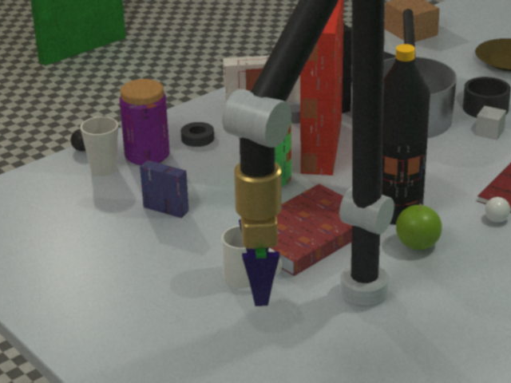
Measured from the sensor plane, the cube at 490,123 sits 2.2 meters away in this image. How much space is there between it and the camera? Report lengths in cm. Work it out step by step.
Depth = 220.0 cm, as given
Answer: 220.0 cm
